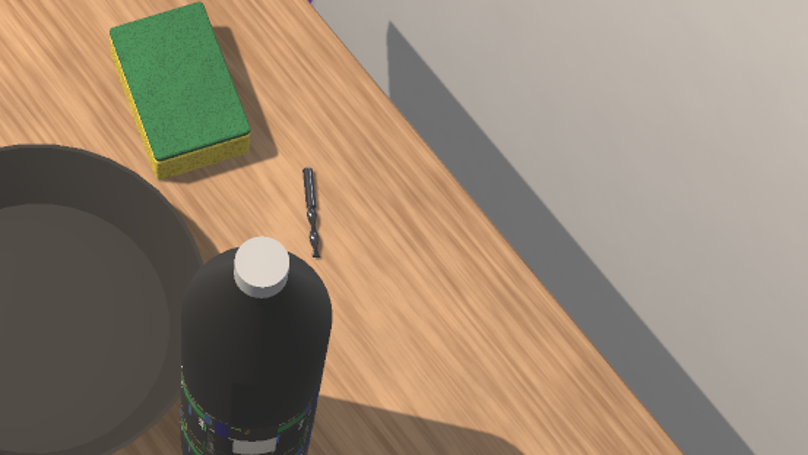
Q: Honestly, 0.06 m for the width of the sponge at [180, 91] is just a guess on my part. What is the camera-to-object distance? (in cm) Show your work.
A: True size ~ 7.5 cm
Edges: (130, 108), (229, 72)
Size in the image = sqrt((229 - 130)**2 + (108 - 72)**2) = 105 px
Focal length ~ 2140 px
Distance from the camera = focal length * true size / size in the image = 2140 * 7.5 / 105 = 152.9 cm
